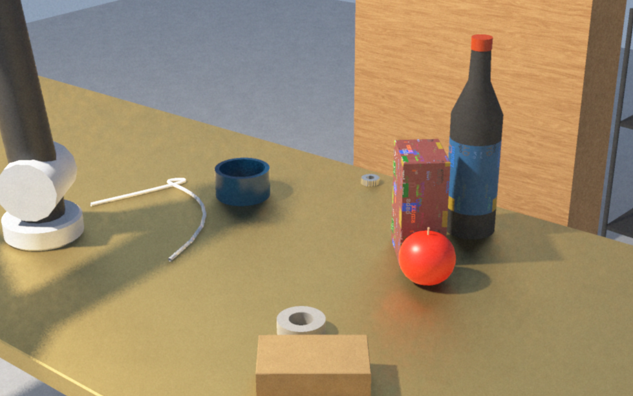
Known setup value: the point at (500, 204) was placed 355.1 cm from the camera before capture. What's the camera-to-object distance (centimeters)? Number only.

355.1

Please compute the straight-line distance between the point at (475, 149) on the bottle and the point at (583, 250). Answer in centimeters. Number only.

23.1

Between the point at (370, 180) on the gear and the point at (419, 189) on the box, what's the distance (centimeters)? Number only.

32.9

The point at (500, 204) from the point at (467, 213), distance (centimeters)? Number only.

204.6

